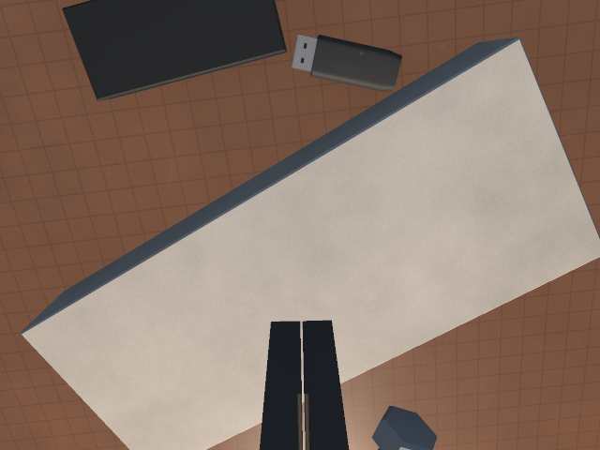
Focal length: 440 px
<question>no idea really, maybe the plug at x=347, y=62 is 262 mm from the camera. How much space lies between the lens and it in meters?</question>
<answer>0.198</answer>
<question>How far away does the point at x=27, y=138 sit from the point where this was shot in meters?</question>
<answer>0.216</answer>
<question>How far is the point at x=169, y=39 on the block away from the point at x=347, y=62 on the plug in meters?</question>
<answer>0.076</answer>
